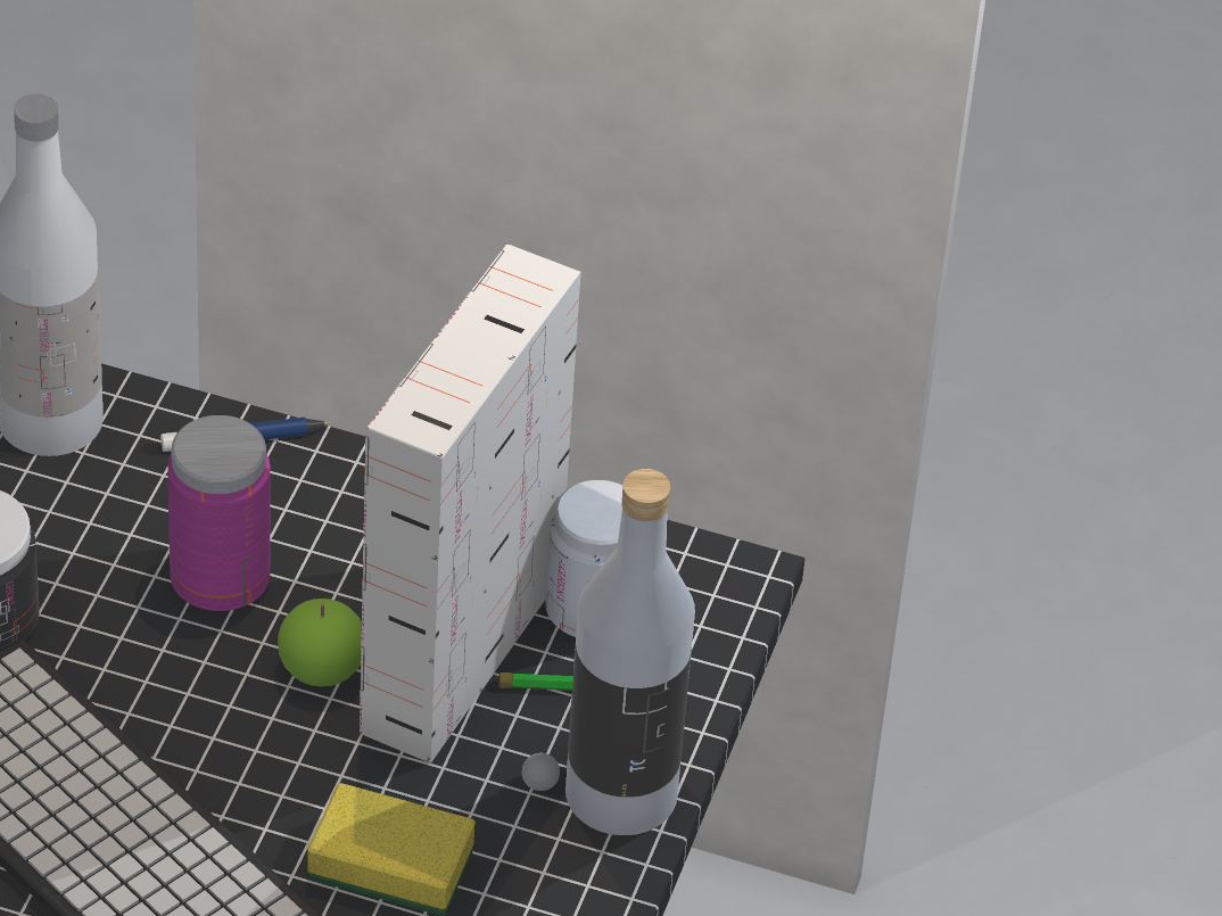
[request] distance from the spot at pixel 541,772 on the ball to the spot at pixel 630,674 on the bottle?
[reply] 0.15 m
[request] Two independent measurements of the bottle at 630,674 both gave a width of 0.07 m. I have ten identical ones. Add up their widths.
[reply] 0.7 m
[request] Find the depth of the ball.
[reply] 3 m
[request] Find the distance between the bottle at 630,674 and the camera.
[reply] 2.89 m
